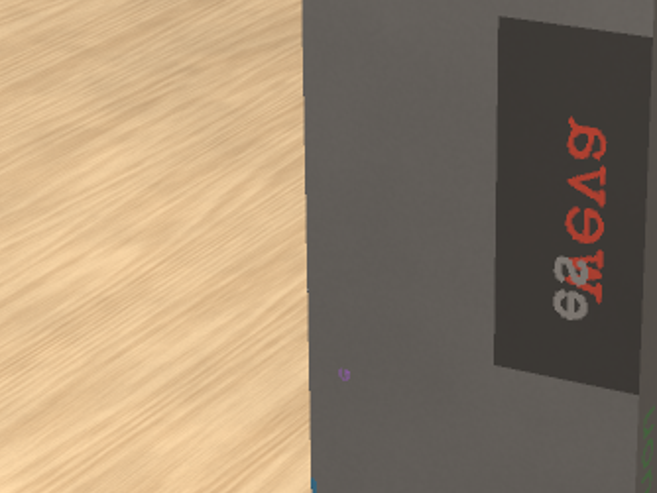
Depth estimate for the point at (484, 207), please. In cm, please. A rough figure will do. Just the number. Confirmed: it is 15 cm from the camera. 15
